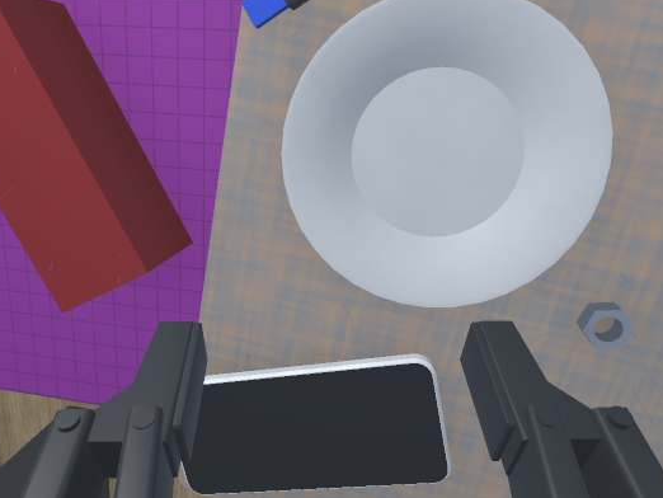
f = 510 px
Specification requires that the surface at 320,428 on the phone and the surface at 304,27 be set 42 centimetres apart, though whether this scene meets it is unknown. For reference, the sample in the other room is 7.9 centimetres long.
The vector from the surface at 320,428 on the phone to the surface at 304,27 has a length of 20.8 centimetres.
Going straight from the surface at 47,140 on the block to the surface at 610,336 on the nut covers 27.3 centimetres.
